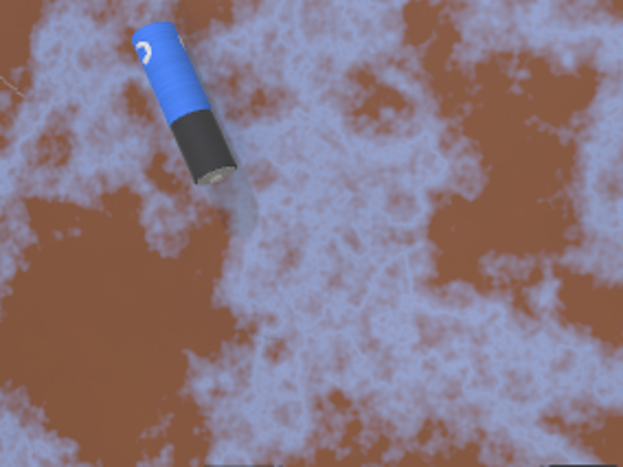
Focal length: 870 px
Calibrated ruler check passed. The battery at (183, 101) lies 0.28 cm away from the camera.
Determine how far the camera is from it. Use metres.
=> About 0.276 metres, going by the photo. Is 0.28 cm a typo?
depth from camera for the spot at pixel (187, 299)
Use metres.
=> 0.291 metres
